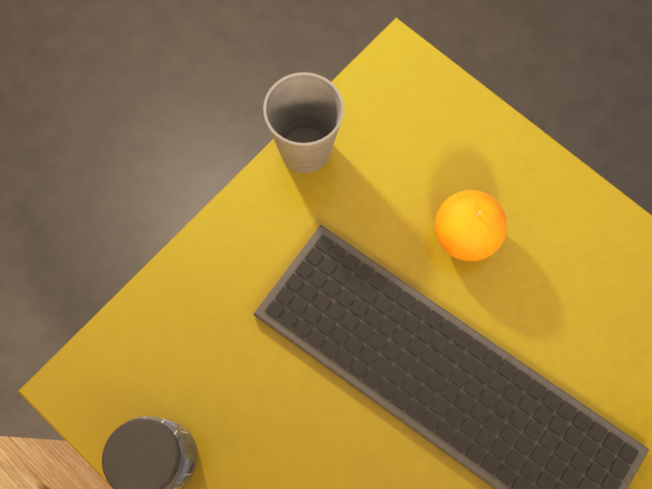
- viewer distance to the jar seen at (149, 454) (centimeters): 68
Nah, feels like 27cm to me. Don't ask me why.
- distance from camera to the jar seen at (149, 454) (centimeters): 68
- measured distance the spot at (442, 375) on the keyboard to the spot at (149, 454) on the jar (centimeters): 32
